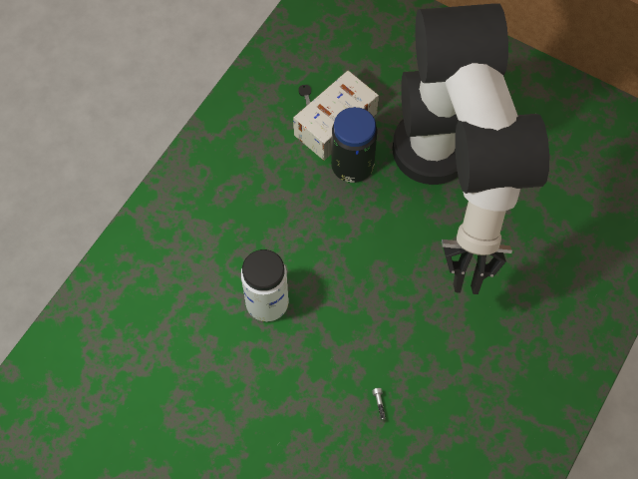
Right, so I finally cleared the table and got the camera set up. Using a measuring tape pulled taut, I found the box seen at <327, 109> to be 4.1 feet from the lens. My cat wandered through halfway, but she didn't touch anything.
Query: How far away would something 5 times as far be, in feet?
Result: 20.5
